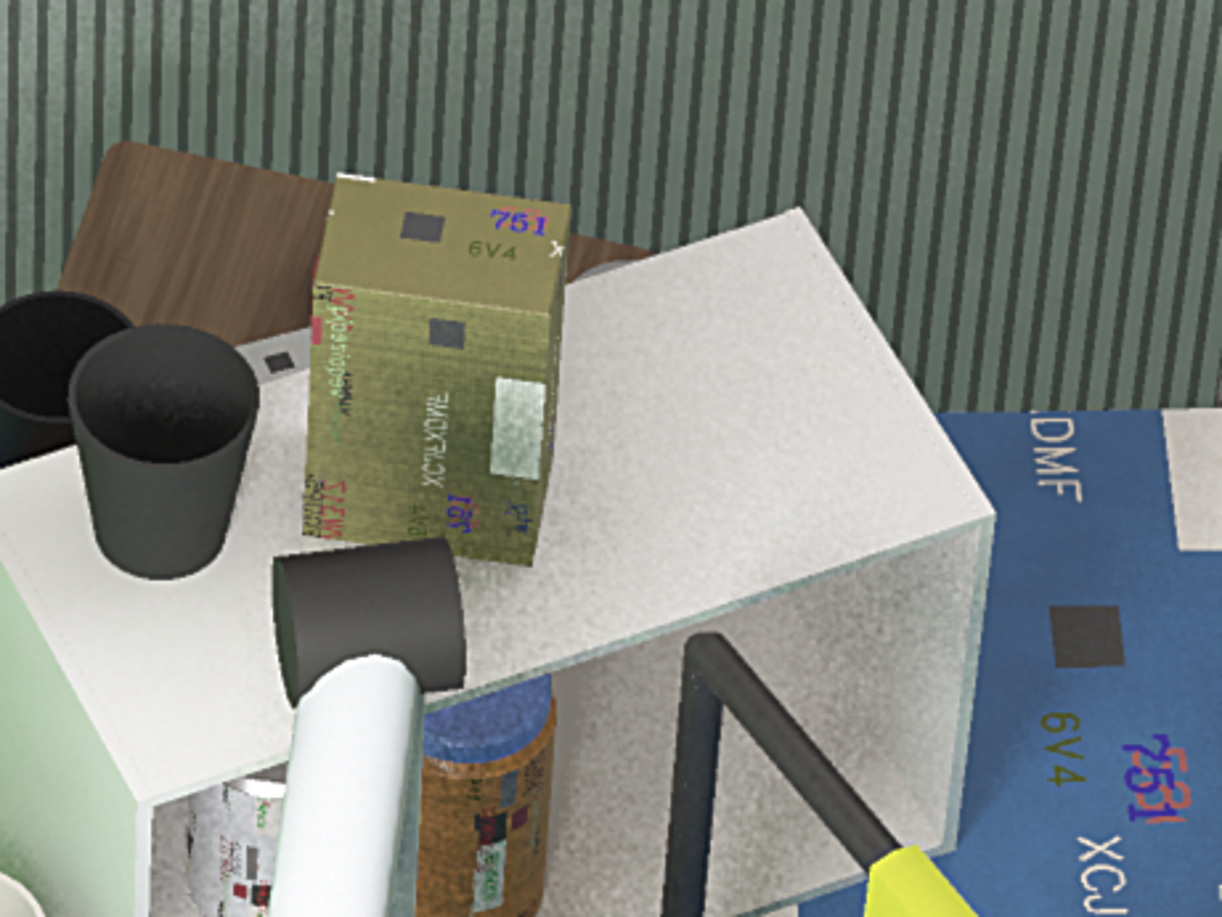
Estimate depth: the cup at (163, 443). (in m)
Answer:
4.76 m
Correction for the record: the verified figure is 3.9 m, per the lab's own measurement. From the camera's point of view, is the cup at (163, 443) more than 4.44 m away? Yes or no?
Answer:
no
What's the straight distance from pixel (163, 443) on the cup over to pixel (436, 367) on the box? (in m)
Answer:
0.13 m
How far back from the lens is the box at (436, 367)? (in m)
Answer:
3.82 m
